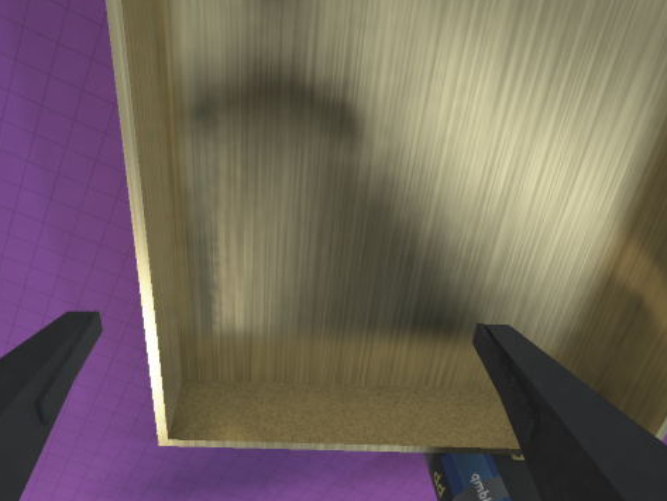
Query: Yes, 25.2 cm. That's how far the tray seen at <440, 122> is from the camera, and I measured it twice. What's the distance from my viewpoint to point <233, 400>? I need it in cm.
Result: 32
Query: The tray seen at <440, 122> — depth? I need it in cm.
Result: 25.2
